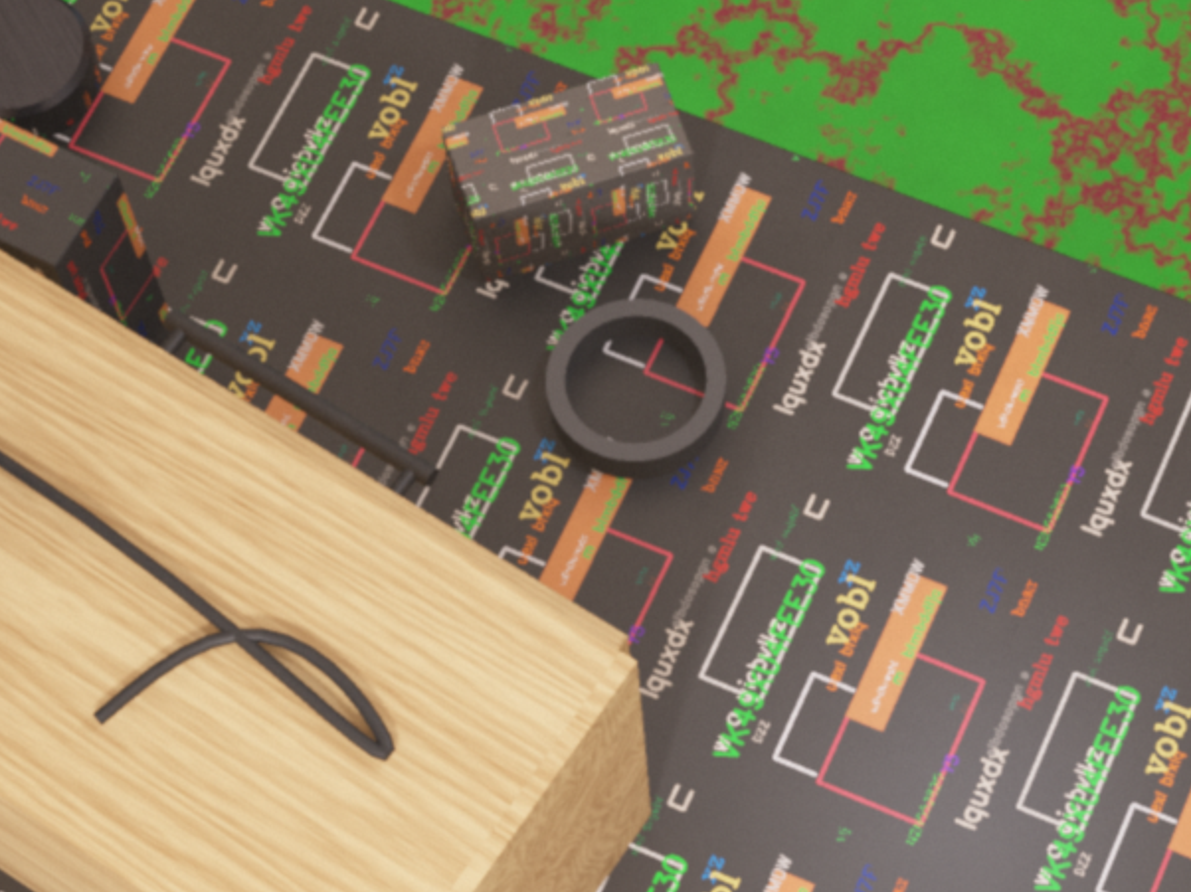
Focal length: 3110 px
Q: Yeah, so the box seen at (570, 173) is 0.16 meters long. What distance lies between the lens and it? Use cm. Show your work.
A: Physical size ≈ 16.0 cm (your figure)
Opposite edges: (458, 207), (685, 137)
Size in the image = √((685 - 458)² + (207 - 137)²) = 238 px
Distance from the camera = focal length · physical size / size in the image = 3110 · 16.0 / 238 = 209.1 cm
